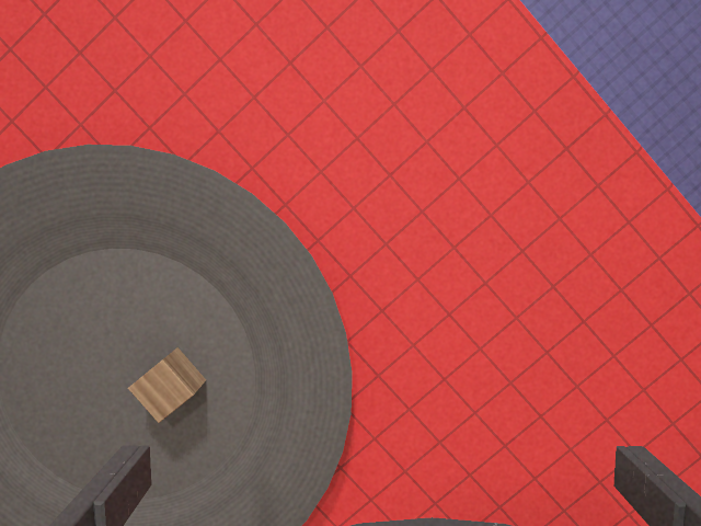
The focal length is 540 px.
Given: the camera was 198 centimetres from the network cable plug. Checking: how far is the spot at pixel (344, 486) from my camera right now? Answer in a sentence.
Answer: The spot at pixel (344, 486) sits 26.2 centimetres from the camera.
